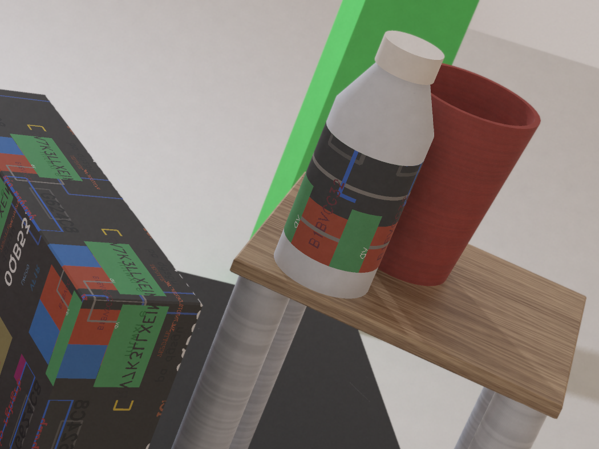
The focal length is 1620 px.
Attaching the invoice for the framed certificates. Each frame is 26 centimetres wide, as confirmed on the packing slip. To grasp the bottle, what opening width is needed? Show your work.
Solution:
Distance from the camera: about 77.0 cm
Edges: (317, 143), (413, 184)
Size in the image = sqrt((413 - 317)^2 + (184 - 143)^2) = 104 px
Real size = distance from the camera * size in the image / focal length = 77.0 * 104 / 1620 = 4.9 cm
